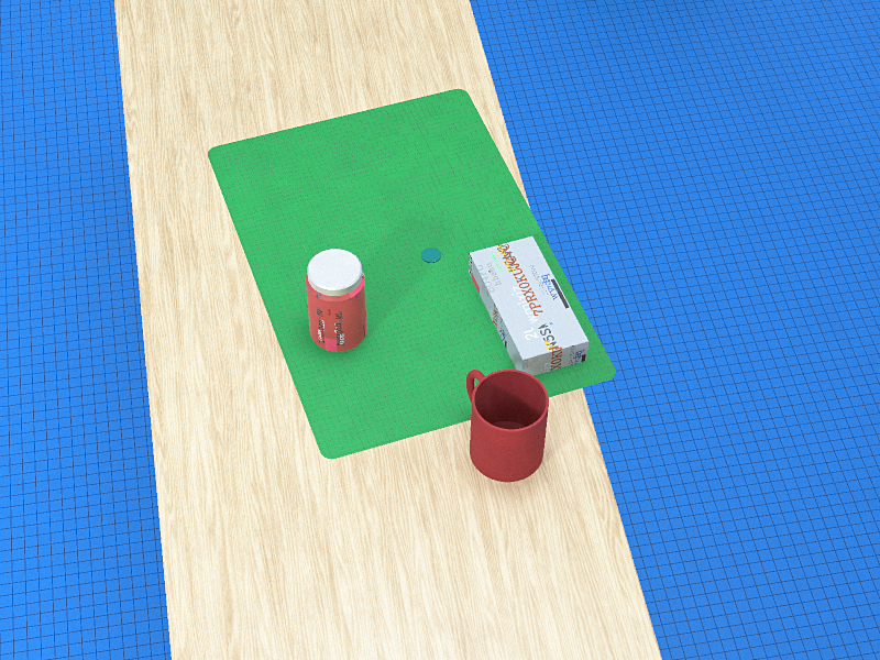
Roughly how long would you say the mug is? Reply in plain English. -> About 0.4 feet.
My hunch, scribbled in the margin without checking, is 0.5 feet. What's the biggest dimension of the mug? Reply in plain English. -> Estimated 0.4 feet.
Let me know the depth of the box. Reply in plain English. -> I'd estimate 6.8 feet.
